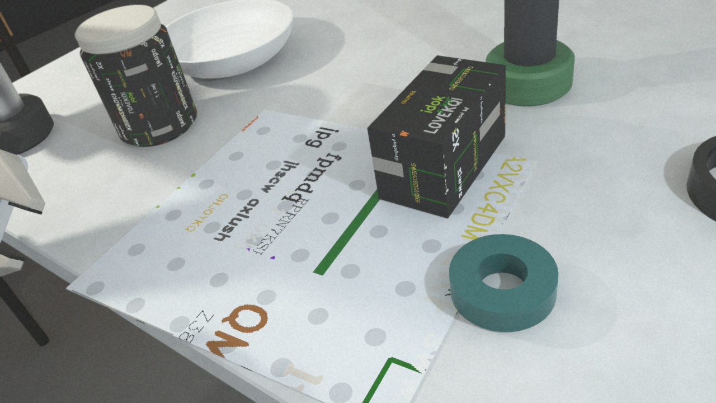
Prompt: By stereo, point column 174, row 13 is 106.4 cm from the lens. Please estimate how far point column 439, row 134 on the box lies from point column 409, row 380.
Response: About 20.3 cm.

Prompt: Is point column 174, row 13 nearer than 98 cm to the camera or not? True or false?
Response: False.

